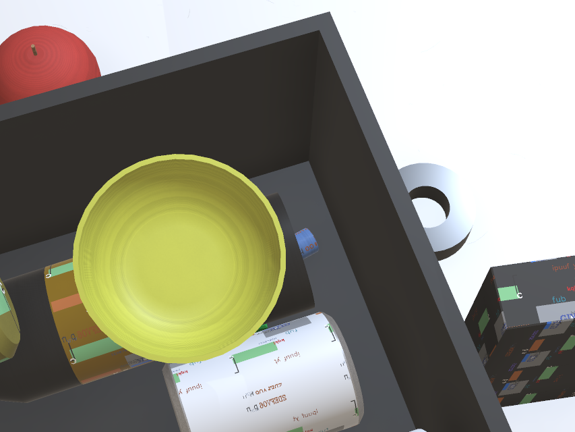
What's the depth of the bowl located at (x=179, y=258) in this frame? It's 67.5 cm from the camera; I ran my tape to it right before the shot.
67.5 cm
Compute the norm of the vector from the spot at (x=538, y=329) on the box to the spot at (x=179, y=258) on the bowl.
20.9 cm
